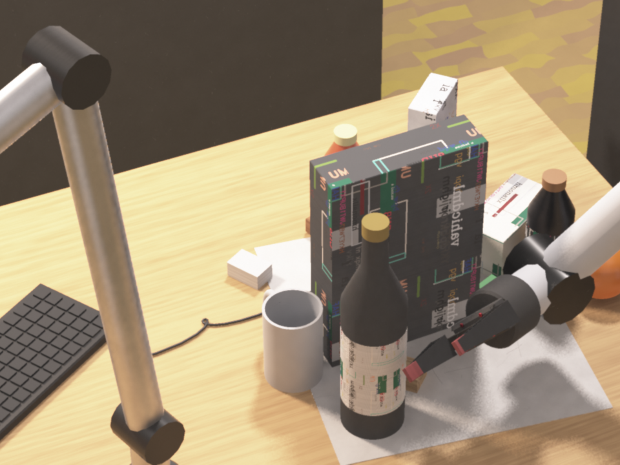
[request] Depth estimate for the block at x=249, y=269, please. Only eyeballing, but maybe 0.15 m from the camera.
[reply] 2.47 m
